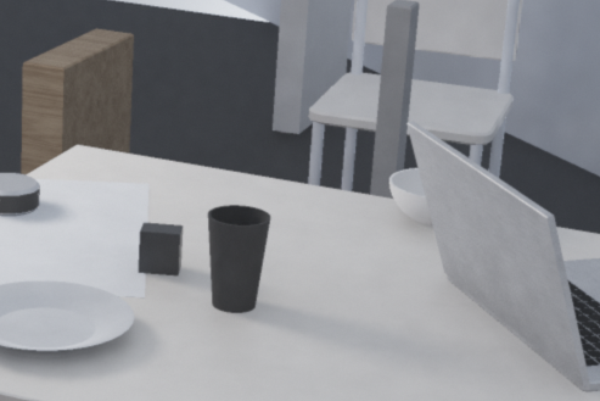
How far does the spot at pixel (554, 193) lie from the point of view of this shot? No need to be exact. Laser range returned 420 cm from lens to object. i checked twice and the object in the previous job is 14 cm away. 420 cm
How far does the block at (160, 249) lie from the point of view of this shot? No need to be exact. approx. 171 cm
